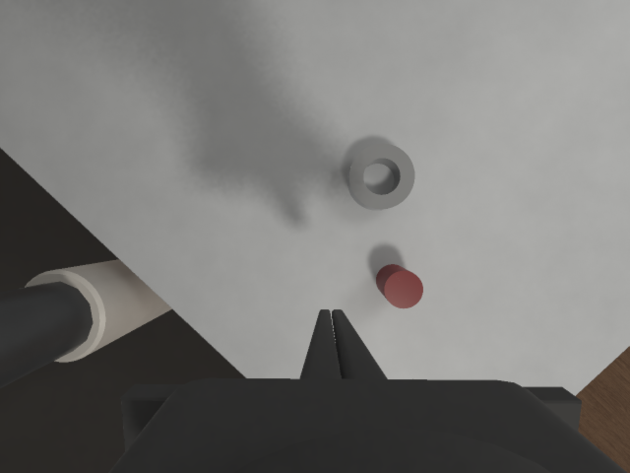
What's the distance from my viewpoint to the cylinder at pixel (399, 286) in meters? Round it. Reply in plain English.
Estimated at 0.2m.

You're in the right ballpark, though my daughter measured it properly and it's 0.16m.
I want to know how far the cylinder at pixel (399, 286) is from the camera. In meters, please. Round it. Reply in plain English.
It's 0.16m.

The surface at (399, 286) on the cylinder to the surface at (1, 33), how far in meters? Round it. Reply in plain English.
0.36m

